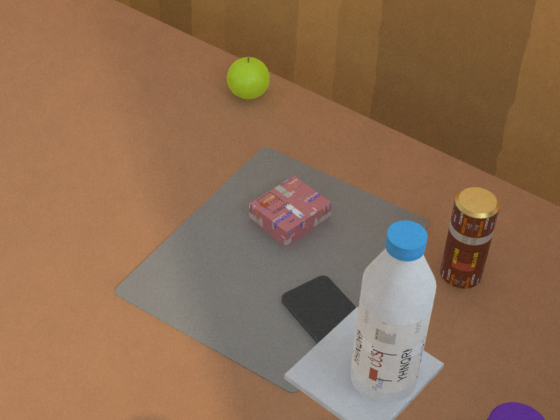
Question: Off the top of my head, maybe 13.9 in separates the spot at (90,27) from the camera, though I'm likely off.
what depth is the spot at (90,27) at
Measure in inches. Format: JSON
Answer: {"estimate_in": 65.3}

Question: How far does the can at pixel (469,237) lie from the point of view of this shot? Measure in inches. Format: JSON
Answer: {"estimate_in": 47.2}

